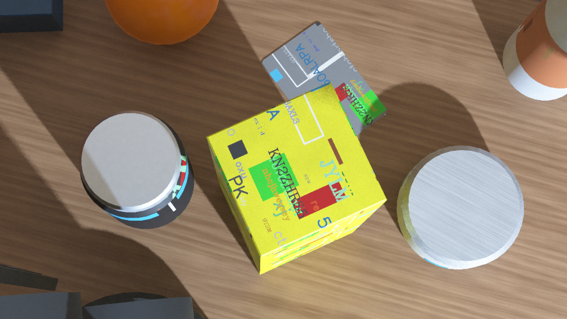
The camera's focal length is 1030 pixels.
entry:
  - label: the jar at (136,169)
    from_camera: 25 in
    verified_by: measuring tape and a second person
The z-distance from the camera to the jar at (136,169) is 25 in.
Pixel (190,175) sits 27.3 in from the camera.
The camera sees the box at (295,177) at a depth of 21.3 in.
